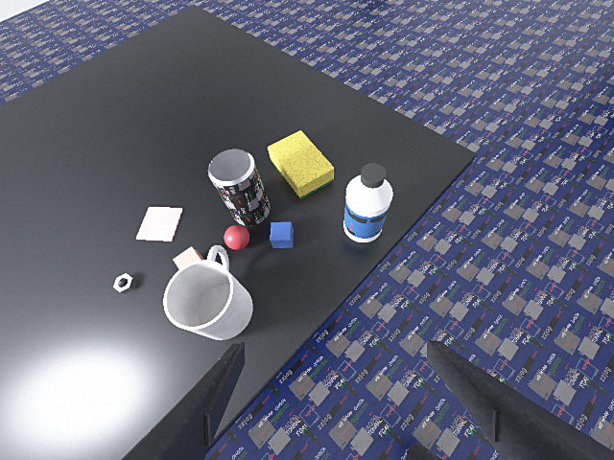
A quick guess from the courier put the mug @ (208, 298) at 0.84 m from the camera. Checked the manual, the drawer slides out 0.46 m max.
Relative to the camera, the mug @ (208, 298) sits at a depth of 0.43 m.
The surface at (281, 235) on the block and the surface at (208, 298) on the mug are 0.15 m apart.
